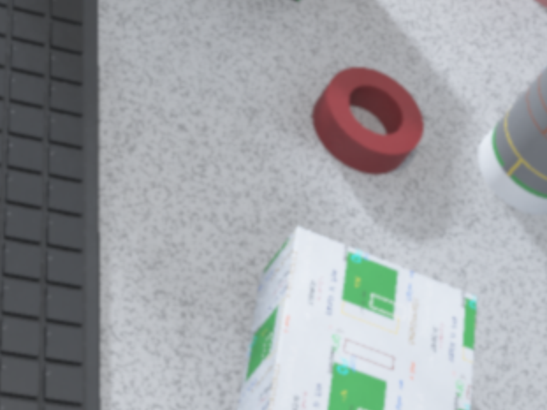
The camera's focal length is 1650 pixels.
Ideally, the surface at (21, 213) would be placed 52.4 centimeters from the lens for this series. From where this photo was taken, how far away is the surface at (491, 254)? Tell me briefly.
About 85.8 centimeters.

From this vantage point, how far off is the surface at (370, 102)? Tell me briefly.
Estimated at 87.5 centimeters.

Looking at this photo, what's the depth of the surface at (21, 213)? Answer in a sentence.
The camera is 72.6 centimeters from the surface at (21, 213).

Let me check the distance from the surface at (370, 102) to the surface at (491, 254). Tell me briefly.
Looks like 10.3 centimeters.

